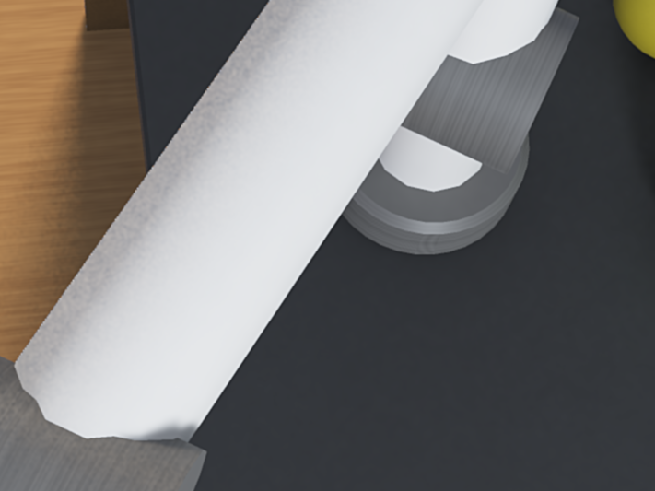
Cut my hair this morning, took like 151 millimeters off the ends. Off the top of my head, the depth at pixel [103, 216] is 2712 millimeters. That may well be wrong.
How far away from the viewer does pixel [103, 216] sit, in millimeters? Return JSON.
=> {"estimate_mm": 1614}
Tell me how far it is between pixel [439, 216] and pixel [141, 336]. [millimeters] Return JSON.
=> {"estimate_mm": 317}
